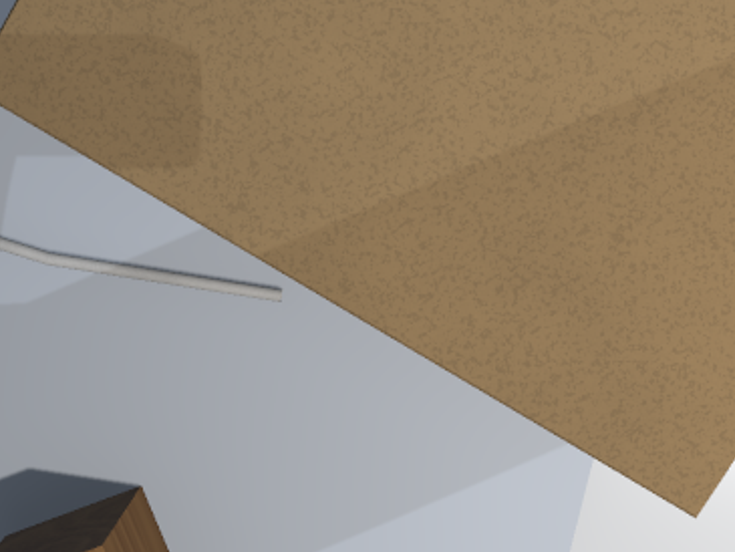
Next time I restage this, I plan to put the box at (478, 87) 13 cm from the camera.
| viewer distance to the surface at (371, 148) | 25 cm |
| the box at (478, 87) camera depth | 24.7 cm |
